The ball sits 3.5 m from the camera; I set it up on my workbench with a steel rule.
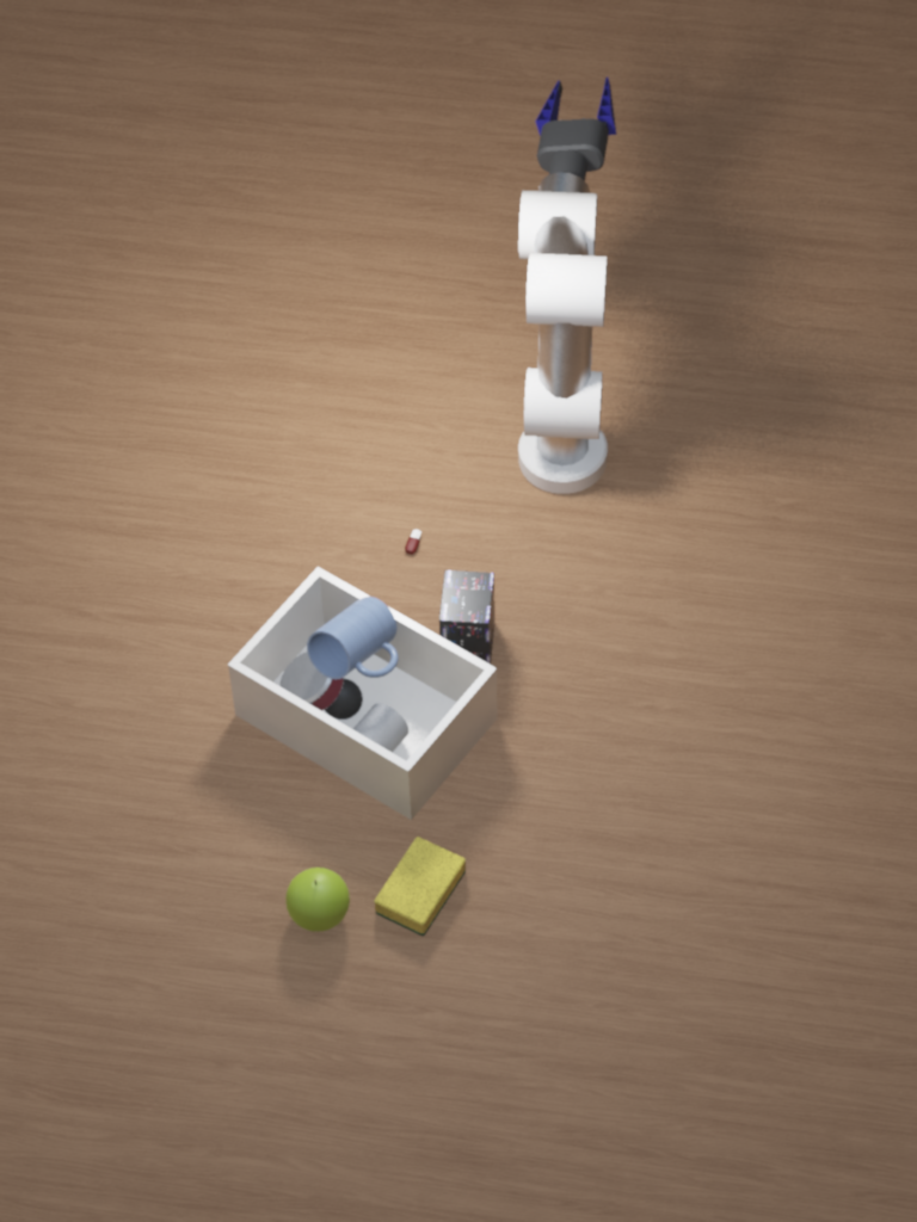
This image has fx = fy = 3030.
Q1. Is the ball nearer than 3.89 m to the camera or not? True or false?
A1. true

